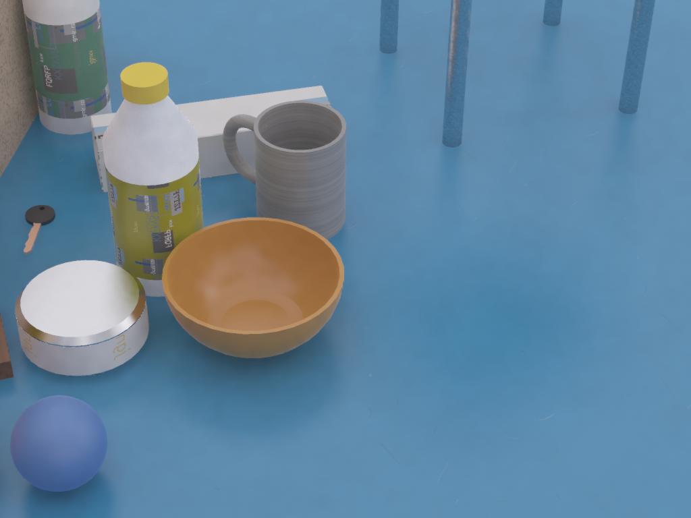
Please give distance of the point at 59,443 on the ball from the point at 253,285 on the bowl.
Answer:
218 millimeters.
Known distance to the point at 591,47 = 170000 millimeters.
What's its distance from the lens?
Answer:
About 1262 millimeters, going by the photo. Is 170000 millimeters a typo?
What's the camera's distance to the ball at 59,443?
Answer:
825 millimeters.
